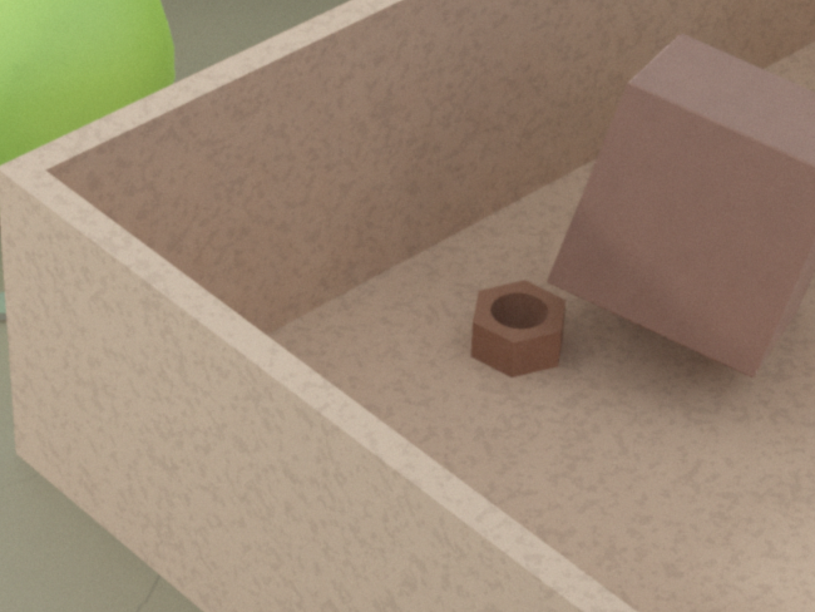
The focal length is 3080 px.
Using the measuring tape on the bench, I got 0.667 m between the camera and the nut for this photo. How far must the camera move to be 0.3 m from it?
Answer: 0.367 m
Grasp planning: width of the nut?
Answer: 0.019 m
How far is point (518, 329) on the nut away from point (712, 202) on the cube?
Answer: 0.055 m
